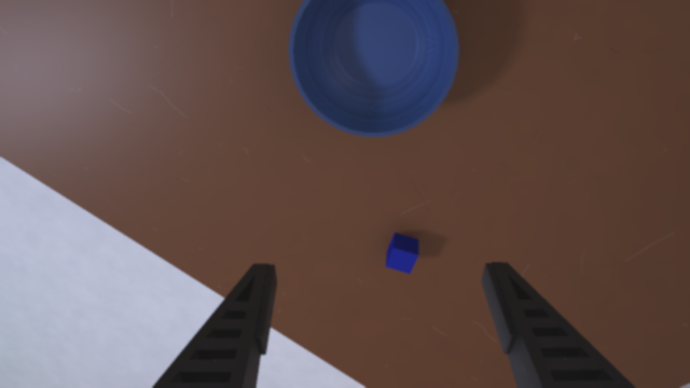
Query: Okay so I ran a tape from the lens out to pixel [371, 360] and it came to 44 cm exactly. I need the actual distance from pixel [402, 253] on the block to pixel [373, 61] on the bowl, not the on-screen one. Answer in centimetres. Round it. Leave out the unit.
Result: 14
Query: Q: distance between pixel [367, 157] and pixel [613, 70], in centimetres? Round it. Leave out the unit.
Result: 16
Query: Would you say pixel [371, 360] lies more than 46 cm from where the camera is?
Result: no
